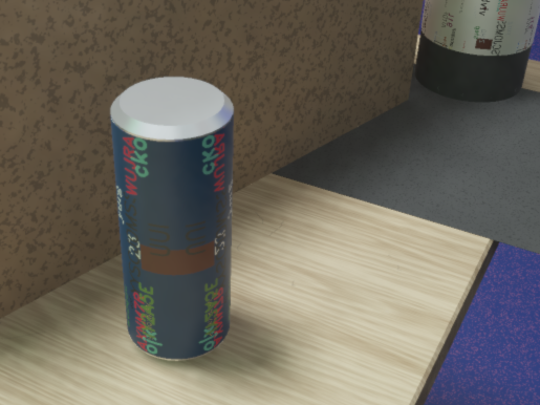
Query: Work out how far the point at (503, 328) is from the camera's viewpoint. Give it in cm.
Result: 133.2 cm
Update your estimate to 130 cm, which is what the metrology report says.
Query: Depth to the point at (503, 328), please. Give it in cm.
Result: 130 cm
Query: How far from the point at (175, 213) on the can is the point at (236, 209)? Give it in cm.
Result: 16.3 cm
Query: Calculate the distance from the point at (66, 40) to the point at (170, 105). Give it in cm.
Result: 7.2 cm
